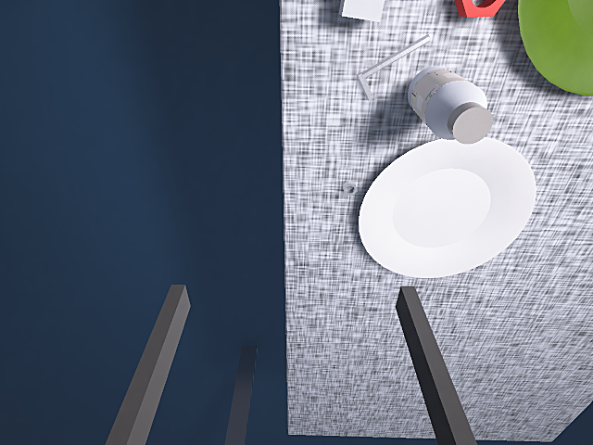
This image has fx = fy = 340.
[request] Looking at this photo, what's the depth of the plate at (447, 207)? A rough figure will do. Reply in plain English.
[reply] Maybe 17 inches.
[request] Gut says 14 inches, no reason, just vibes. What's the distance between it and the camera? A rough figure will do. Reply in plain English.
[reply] Estimated at 17 inches.
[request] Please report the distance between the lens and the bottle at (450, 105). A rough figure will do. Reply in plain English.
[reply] The bottle at (450, 105) sits about 11 inches away.
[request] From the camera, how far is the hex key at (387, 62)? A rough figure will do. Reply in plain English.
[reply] The depth is 13 inches.
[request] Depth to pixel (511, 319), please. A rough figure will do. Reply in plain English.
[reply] 22 inches or so.
